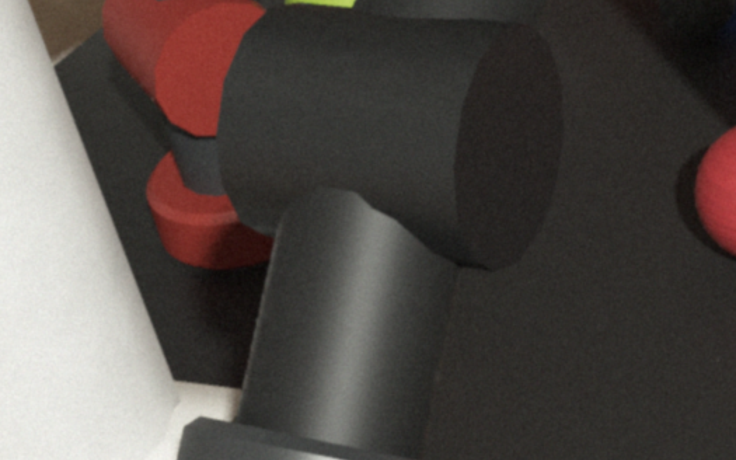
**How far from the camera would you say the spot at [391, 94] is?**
Roughly 0.413 m from the viewpoint.

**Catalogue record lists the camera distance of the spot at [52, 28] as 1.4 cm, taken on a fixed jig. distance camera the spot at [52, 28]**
1.4 cm can't be right. It looks like about 1.367 m.

